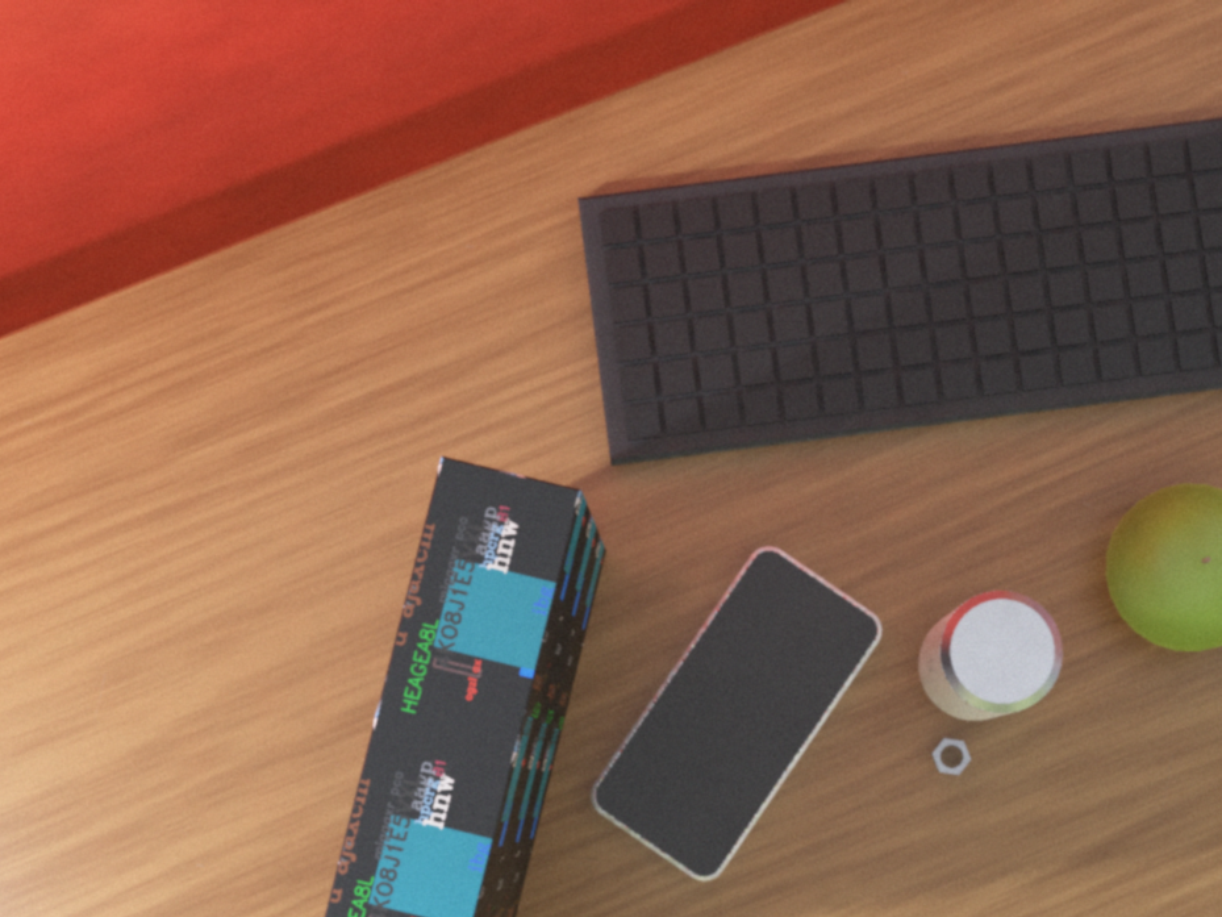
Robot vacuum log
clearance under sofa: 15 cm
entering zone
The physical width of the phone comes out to 7 cm.
